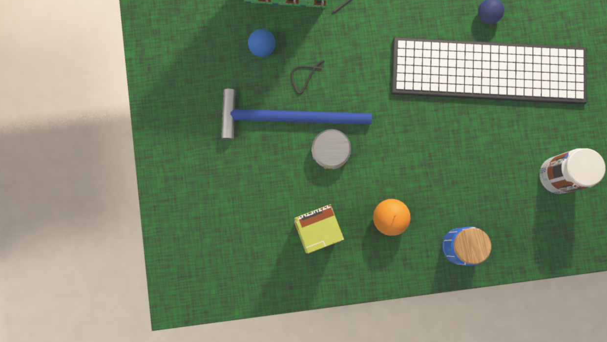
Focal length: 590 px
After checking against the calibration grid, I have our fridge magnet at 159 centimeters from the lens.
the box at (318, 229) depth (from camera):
109 centimeters
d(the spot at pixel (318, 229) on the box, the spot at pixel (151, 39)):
61 centimeters
